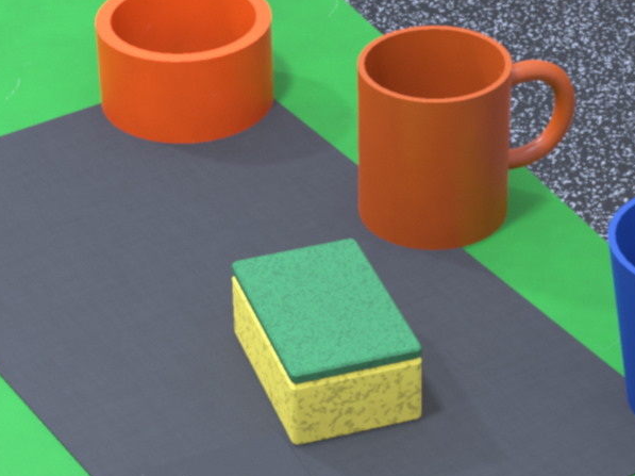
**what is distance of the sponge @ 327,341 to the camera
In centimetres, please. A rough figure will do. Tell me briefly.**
Estimated at 104cm.

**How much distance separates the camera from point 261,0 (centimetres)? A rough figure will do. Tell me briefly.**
Estimated at 127cm.

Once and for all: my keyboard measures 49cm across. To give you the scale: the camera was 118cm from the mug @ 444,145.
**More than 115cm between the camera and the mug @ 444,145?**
yes

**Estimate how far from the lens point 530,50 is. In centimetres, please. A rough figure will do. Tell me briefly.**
280cm from the camera.

